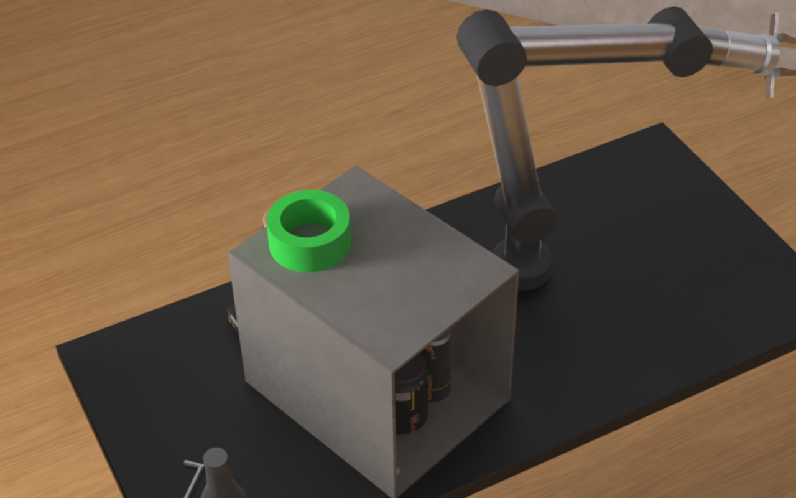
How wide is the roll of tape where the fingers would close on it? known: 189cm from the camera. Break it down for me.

Distance = 189.0 cm (given)
Edges: (268, 233), (350, 229)
Apparent span = sqrt((350 - 268)^2 + (233 - 229)^2) = 82 px
Focal length ≈ 1410 px
Real span = distance * apparent span / focal length = 189.0 * 82 / 1410 = 11.0 cm
